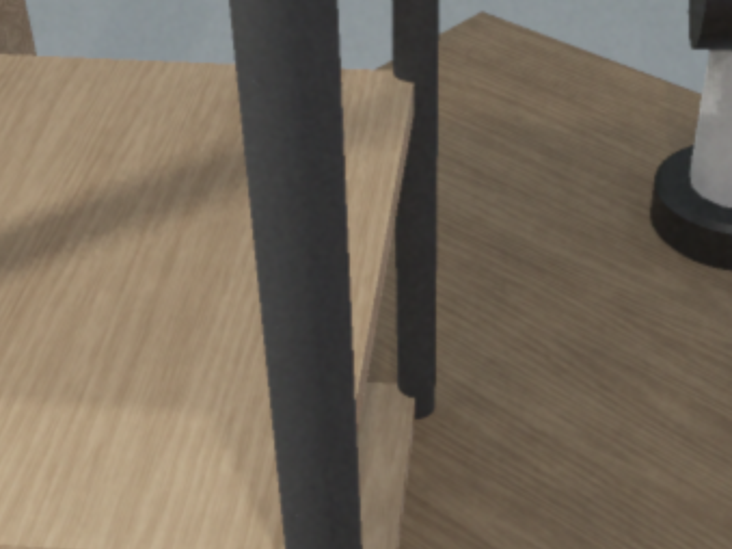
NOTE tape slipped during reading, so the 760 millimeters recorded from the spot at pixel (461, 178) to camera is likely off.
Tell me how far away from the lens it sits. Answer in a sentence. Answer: The spot at pixel (461, 178) sits about 866 millimeters away.
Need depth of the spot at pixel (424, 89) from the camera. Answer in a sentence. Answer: The camera is 555 millimeters from the spot at pixel (424, 89).
